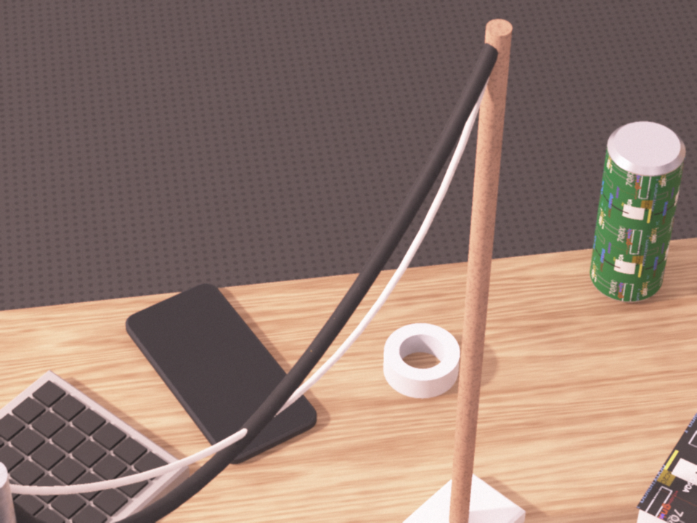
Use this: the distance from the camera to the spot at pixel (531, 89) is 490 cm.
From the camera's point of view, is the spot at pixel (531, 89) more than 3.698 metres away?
yep
